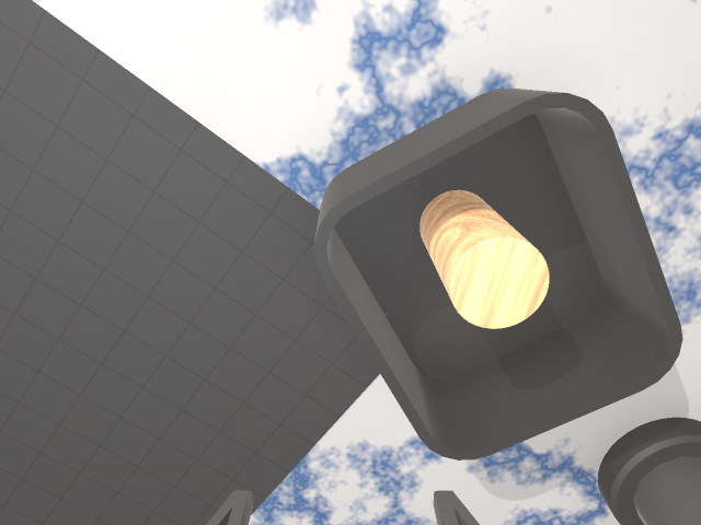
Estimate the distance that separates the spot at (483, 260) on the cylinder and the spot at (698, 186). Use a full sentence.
Taking depth into account, the spot at (483, 260) on the cylinder and the spot at (698, 186) are 0.17 metres apart.
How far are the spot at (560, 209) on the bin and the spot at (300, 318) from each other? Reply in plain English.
Straight-line distance, the spot at (560, 209) on the bin to the spot at (300, 318): 0.164 metres.
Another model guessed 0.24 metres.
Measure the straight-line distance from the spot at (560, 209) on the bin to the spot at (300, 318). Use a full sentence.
From the spot at (560, 209) on the bin to the spot at (300, 318) it is 0.164 metres.
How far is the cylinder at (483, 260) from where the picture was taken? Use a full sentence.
The camera sees the cylinder at (483, 260) at a depth of 0.201 metres.
